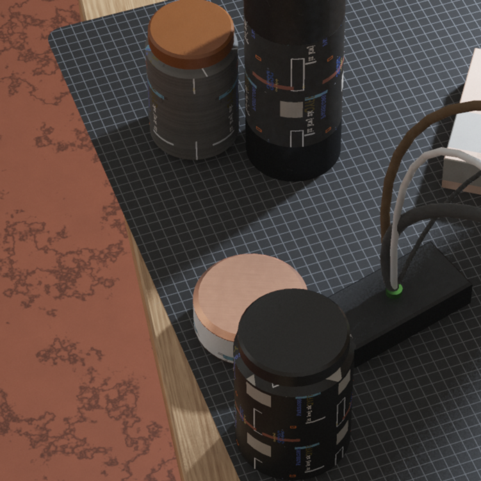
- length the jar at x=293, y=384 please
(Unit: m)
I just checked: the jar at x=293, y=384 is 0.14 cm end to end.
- I think there's been a mix-up: it looks like 0.14 meters, not 0.14 cm.
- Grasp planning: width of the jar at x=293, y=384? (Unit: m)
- About 0.08 meters.
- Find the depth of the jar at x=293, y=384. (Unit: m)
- About 1.52 meters.
